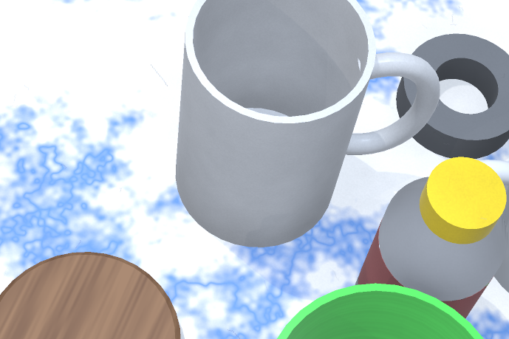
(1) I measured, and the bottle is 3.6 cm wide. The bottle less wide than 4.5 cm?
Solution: yes
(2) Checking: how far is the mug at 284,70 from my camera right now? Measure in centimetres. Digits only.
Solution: 39.9
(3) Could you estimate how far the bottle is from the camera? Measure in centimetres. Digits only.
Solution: 32.6
